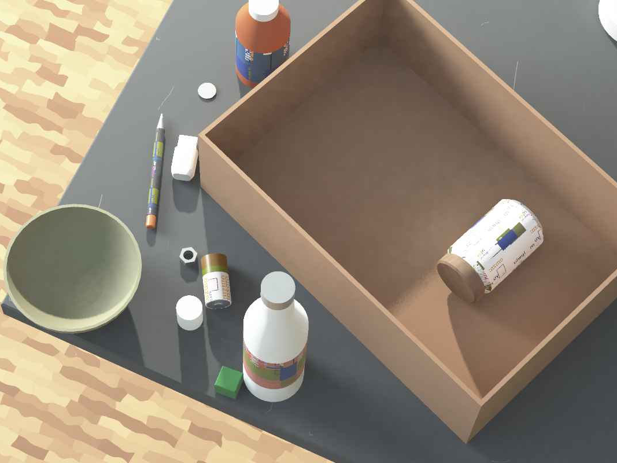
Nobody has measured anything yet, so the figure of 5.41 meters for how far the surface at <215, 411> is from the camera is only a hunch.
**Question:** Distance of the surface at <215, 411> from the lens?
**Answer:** Roughly 2.67 meters

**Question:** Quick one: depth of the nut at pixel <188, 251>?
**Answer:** Roughly 1.81 meters

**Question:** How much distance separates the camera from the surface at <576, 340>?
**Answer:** Roughly 1.79 meters

